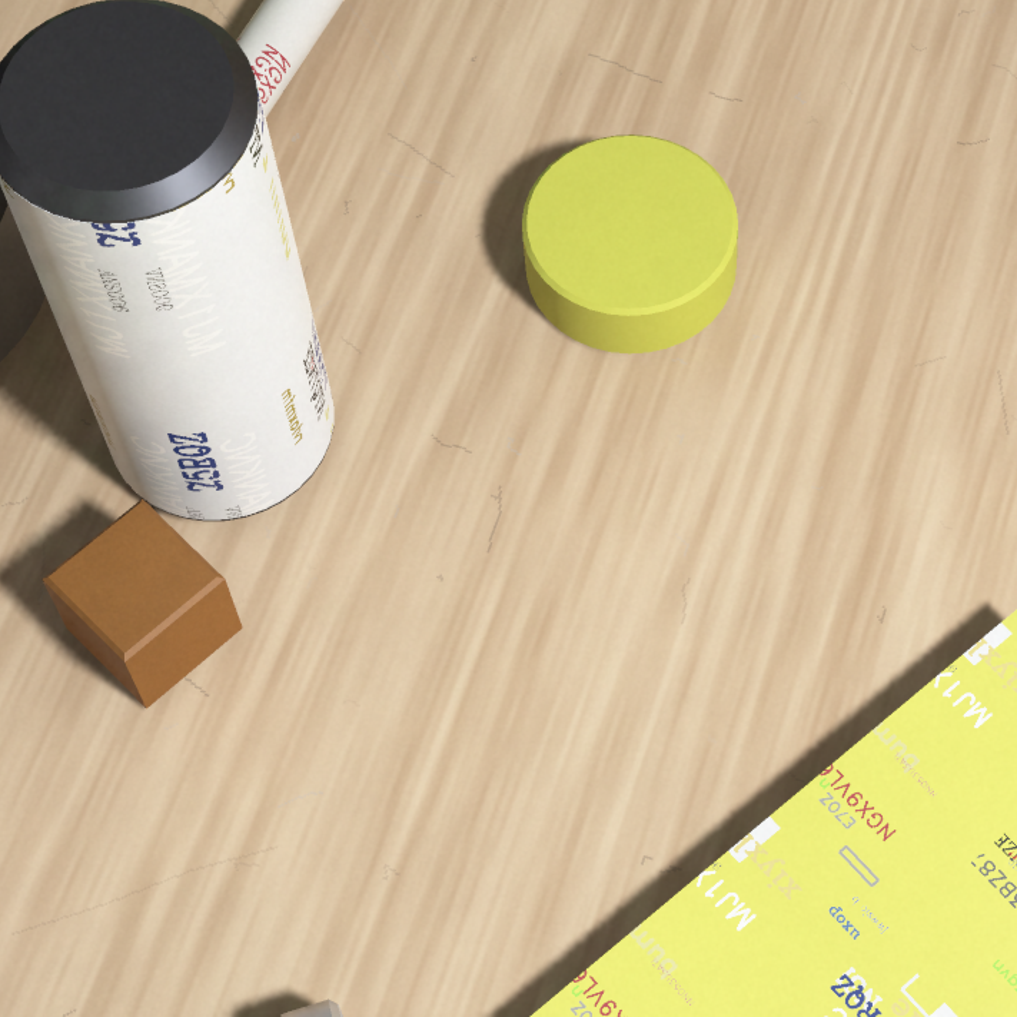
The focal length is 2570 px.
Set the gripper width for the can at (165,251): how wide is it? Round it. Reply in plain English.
Around 5 cm, I'd say.
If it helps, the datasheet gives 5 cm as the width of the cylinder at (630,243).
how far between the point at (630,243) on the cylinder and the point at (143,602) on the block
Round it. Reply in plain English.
14 cm
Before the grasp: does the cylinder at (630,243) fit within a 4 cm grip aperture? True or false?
False.
